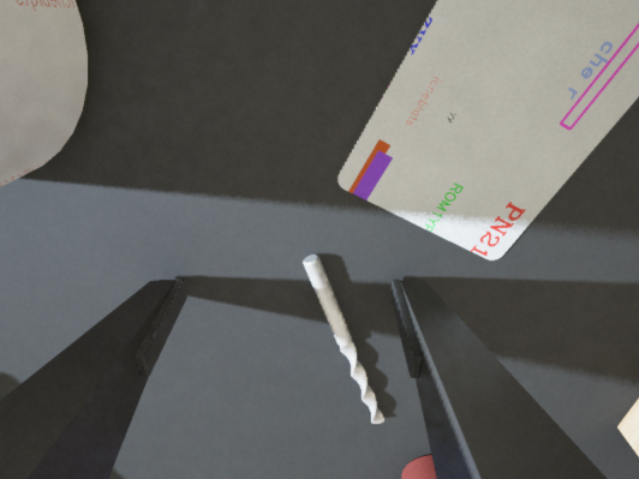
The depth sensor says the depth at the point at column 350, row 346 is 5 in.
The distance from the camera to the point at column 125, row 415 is 3.4 in.
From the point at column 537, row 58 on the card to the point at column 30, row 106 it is 4.1 in.
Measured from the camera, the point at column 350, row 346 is 5 in away.
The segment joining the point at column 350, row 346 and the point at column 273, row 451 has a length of 2.6 in.
